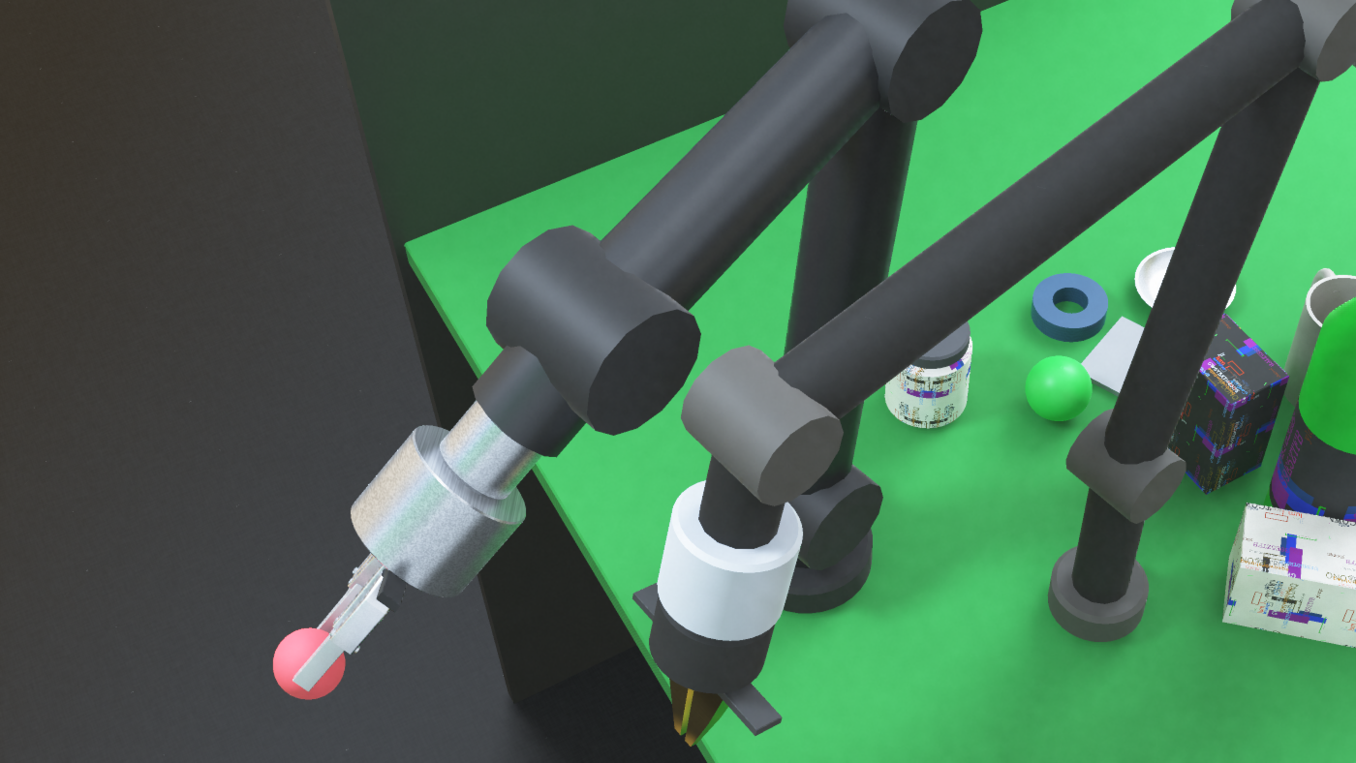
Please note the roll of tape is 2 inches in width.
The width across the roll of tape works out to 2 inches.
